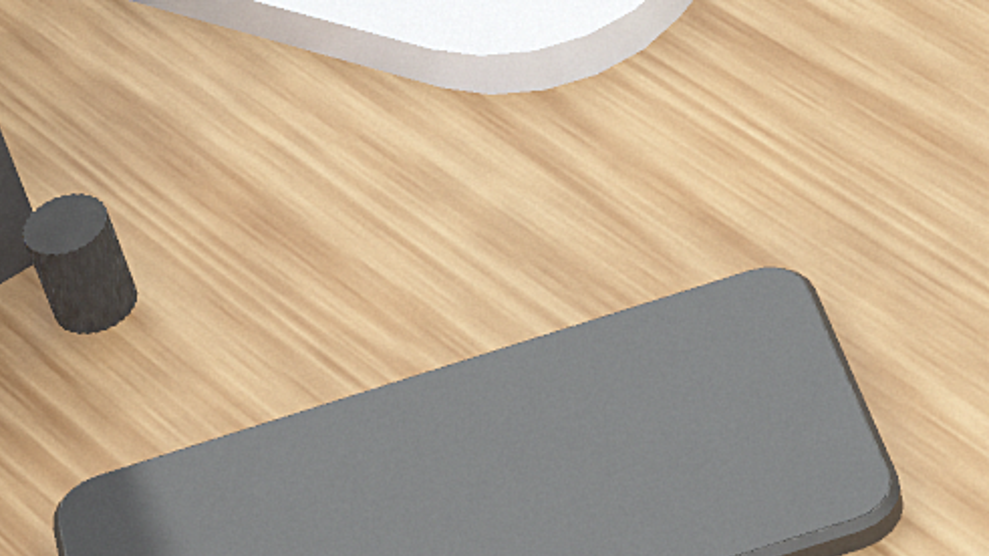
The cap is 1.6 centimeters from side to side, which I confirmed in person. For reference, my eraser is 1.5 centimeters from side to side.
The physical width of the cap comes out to 1.6 centimeters.
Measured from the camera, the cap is 72 centimeters away.
